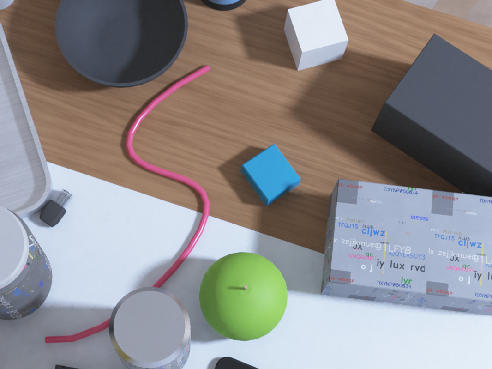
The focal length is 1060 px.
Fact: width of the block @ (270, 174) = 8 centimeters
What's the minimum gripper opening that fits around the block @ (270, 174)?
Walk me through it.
True size = 8.0 cm (as stated)
So the width is 8.0 cm.
